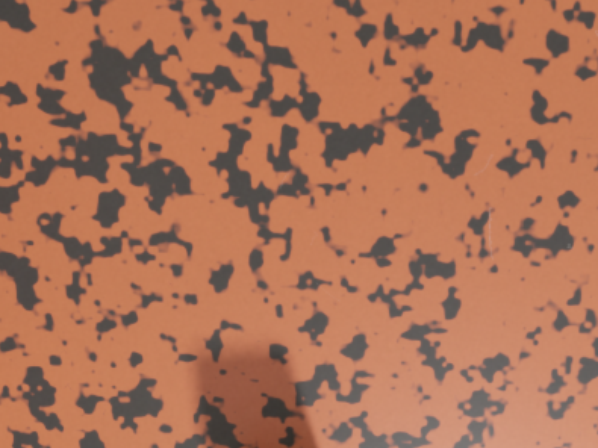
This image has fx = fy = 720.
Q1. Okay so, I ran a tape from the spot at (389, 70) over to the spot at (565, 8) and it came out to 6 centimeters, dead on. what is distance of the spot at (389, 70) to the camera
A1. 24.2 centimeters

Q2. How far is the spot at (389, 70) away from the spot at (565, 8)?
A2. 6 centimeters

